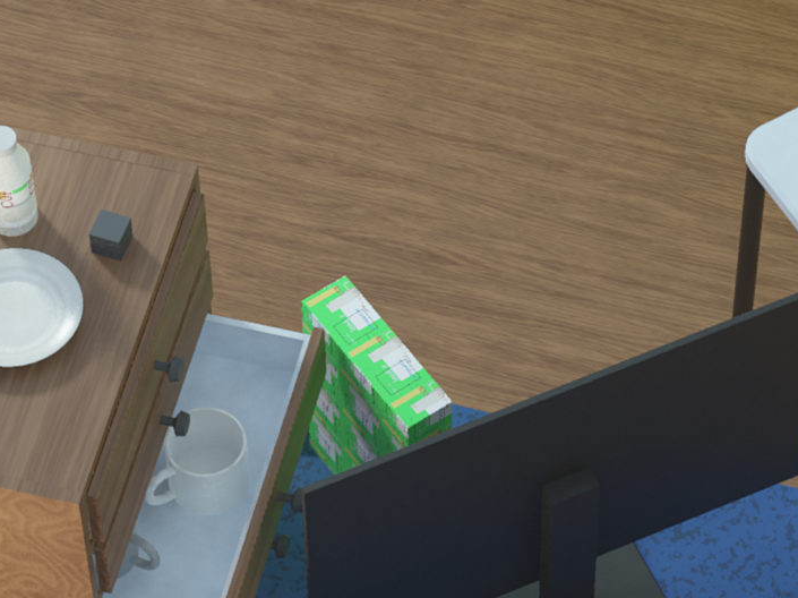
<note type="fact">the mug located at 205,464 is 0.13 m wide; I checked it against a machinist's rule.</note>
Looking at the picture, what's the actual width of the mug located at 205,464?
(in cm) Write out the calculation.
Actual size: about 13.0 cm (your figure)
There's nothing to calculate: the width is 13.0 cm.
